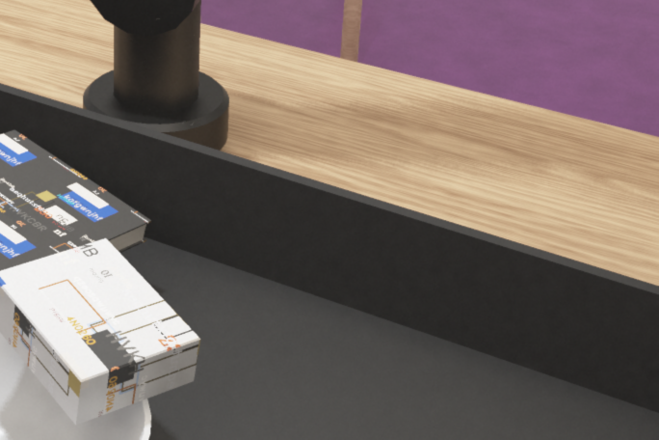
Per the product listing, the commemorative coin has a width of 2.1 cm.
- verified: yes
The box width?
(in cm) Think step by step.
Depth ≈ 84.8 cm
Edges: (35, 374), (147, 282)
Size in the image = sqrt((147 - 35)^2 + (374 - 282)^2) = 145 px
Focal length ≈ 1690 px
Real size = depth * size in the image / focal length = 84.8 * 145 / 1690 = 7.3 cm
